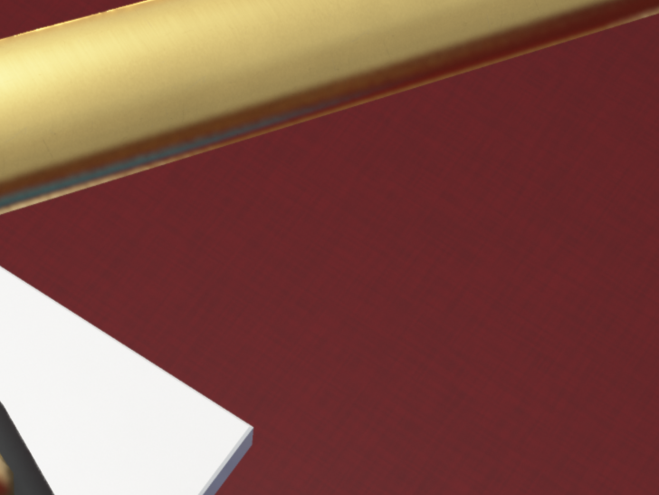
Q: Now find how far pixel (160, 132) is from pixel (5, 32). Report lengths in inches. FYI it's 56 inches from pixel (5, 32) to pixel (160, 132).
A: 56 inches.
